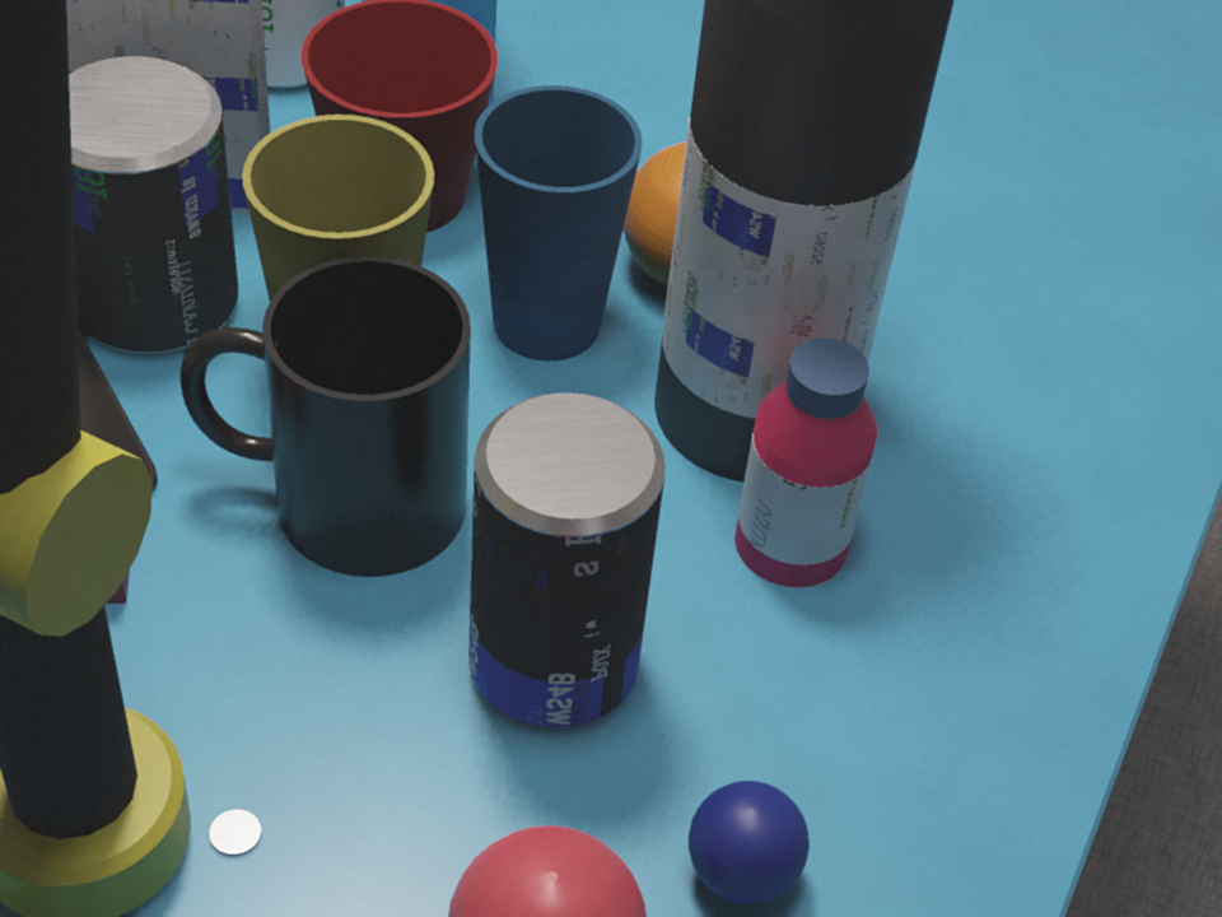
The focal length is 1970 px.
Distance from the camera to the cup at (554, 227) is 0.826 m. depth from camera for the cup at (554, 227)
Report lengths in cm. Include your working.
Distance = 82.6 cm (given)
So the depth is 82.6 cm.
